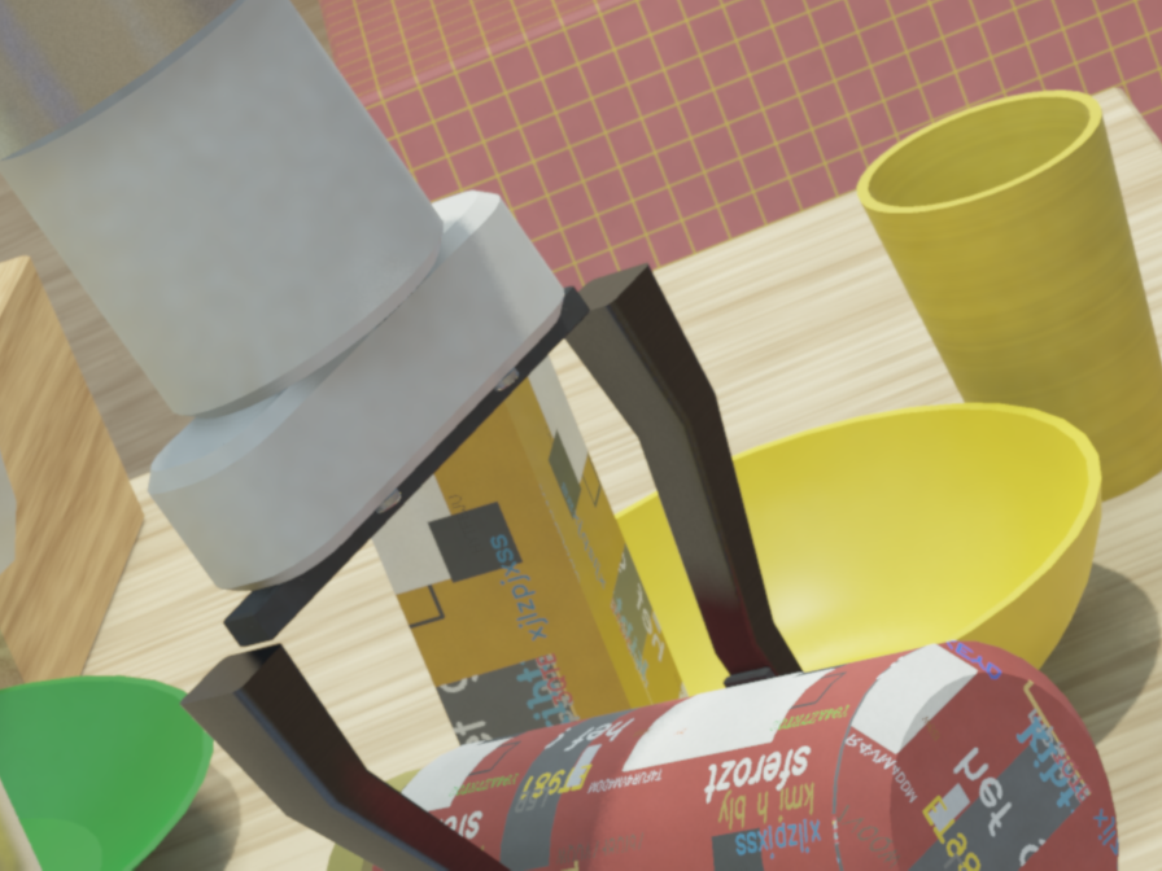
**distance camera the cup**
137 cm.

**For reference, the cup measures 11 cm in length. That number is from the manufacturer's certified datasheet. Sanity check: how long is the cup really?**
11 cm.

